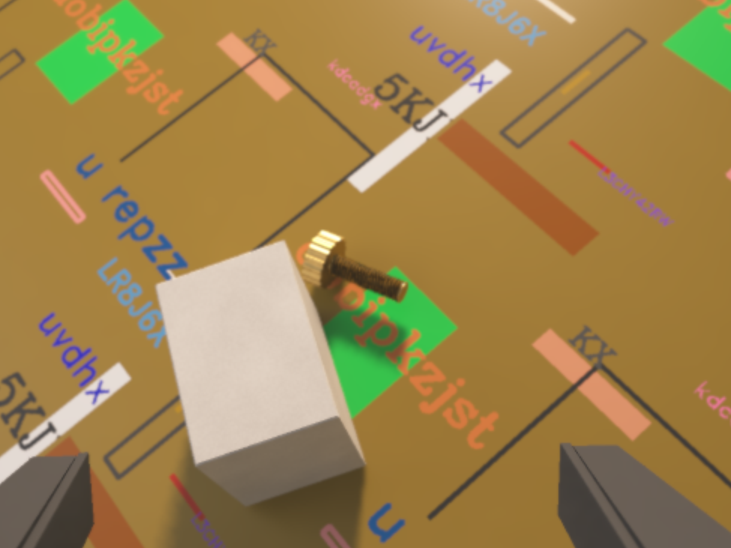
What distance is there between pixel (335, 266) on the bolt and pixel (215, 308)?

Around 6.1 cm.

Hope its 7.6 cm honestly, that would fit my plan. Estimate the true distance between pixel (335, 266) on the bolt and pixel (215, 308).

Just about 6.1 cm.

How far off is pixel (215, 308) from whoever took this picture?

Looks like 26.1 cm.

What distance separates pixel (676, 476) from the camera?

The depth is 28 cm.

